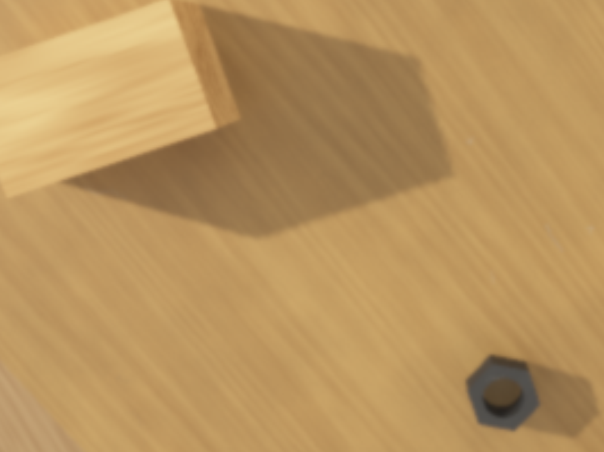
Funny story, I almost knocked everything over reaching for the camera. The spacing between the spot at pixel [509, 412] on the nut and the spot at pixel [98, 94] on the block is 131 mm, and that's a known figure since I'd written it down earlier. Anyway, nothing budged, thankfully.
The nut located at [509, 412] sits 266 mm from the camera.
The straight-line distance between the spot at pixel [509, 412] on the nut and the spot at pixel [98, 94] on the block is 131 mm.
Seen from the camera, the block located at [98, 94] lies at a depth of 240 mm.
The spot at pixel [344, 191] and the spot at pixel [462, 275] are 38 mm apart.
